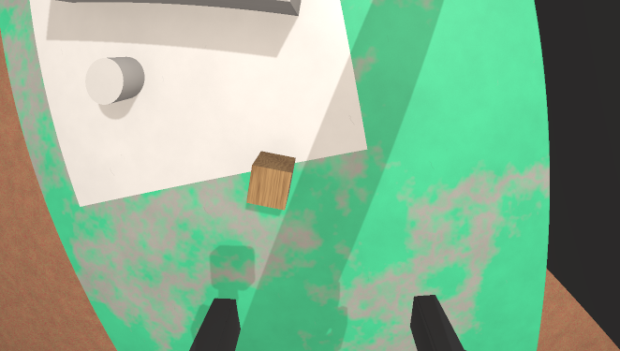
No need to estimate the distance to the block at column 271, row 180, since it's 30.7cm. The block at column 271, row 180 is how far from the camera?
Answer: The block at column 271, row 180 is at a depth of 30.7cm.
